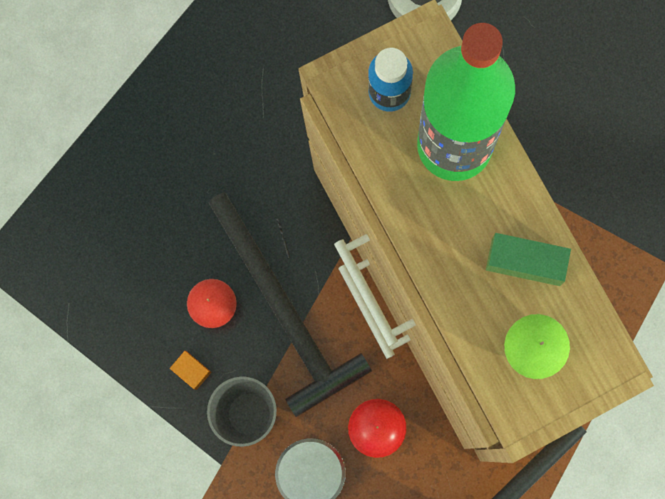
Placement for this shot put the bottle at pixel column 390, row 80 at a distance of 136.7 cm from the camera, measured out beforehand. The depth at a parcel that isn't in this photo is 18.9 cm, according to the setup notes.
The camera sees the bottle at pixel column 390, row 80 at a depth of 136.7 cm.
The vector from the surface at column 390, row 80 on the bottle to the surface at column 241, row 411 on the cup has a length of 66.4 cm.
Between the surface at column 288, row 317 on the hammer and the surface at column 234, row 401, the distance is 15.2 cm.
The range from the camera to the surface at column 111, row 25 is 311.4 cm.
